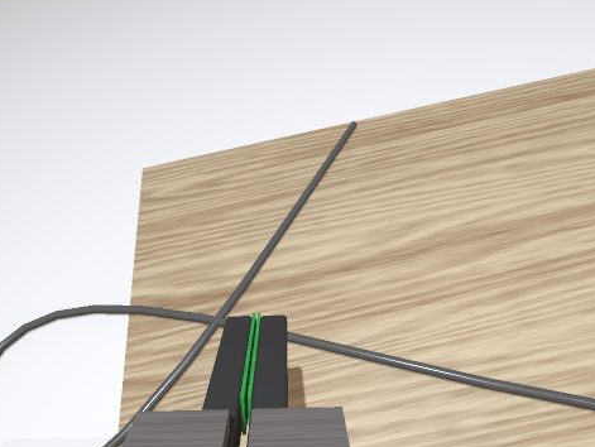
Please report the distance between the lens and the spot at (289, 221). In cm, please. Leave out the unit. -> 23
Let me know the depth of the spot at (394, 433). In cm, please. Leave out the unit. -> 16.4
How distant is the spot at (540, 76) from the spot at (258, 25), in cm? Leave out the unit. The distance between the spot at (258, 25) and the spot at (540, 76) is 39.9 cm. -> 39.9
